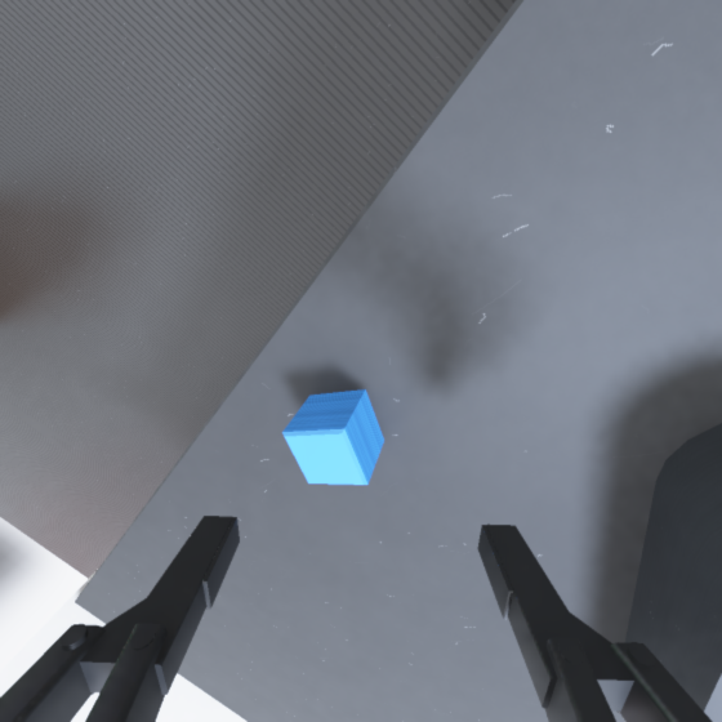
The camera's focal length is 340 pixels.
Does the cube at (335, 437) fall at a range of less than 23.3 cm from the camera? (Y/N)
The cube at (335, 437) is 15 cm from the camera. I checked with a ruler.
Y
